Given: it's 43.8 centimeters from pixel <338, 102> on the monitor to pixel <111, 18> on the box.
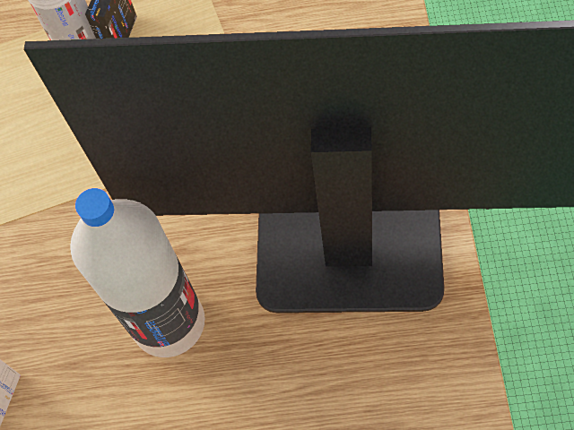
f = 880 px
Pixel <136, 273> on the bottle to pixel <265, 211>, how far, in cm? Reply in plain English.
It comes to 18 centimeters.
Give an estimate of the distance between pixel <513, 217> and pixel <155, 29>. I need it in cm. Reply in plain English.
81.4 centimeters
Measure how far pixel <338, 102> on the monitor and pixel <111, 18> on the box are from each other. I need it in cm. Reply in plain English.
It's 43.8 centimeters, as stated.
